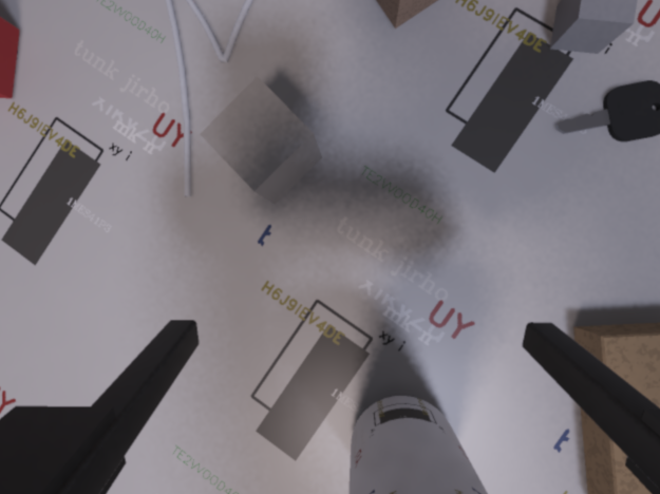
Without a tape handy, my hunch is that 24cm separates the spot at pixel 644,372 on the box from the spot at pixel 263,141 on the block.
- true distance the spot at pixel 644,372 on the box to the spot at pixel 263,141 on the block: 19cm
